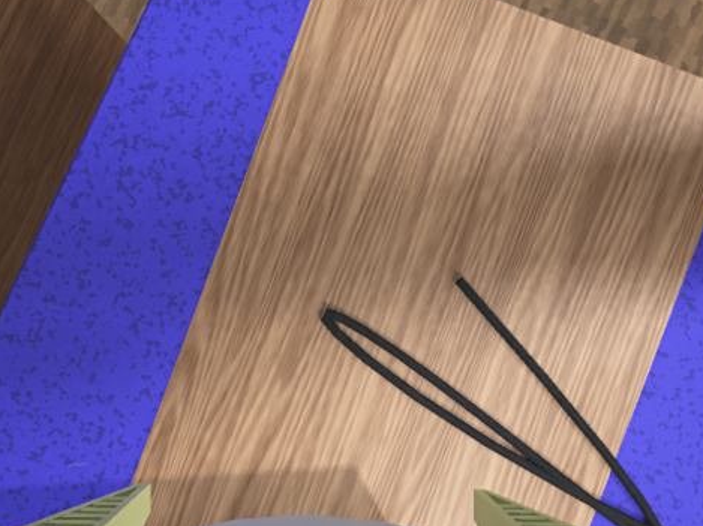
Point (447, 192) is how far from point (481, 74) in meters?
0.063
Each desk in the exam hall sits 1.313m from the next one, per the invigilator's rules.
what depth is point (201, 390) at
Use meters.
0.348
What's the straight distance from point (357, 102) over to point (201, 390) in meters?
0.166
